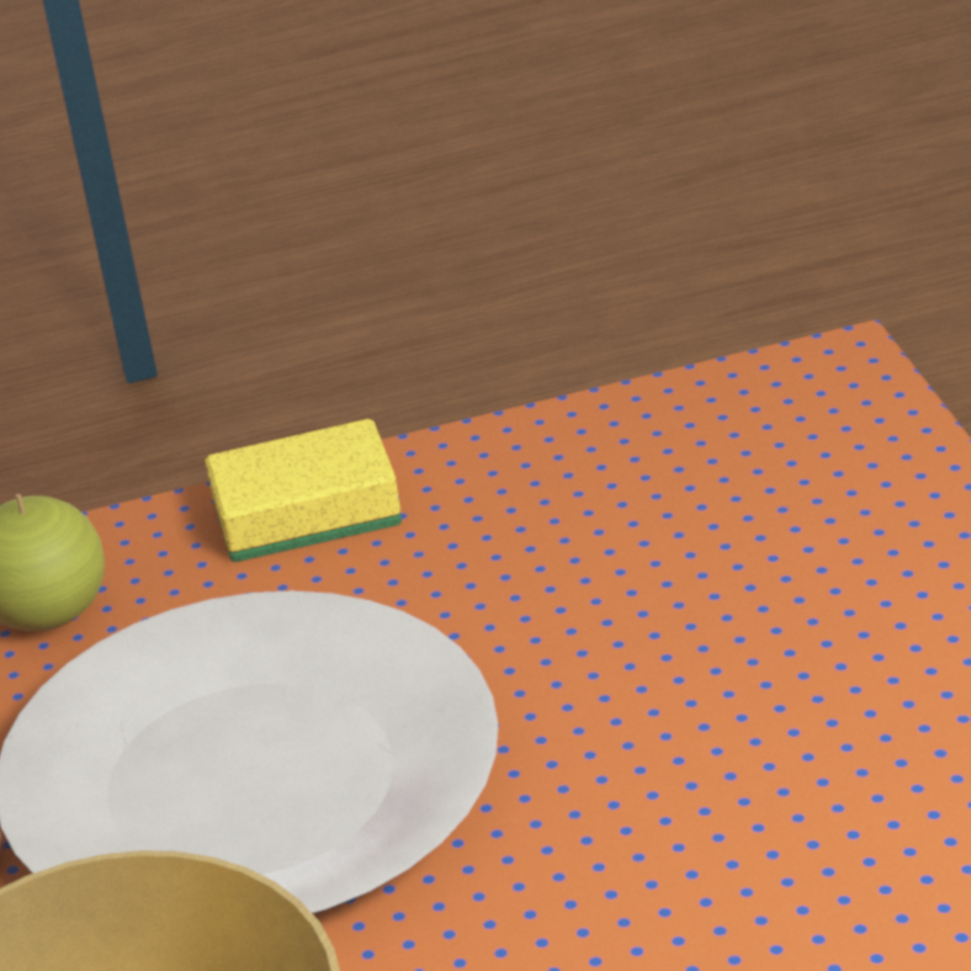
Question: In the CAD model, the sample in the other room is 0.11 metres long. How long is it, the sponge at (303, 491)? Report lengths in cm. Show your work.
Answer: Depth ≈ 134.1 cm
Edges: (216, 510), (392, 470)
Size in pixels = √((392 − 216)² + (510 − 470)²) = 180 px
Focal length ≈ 2720 px
Real size = depth × size in pixels / focal length = 134.1 × 180 / 2720 = 8.9 cm
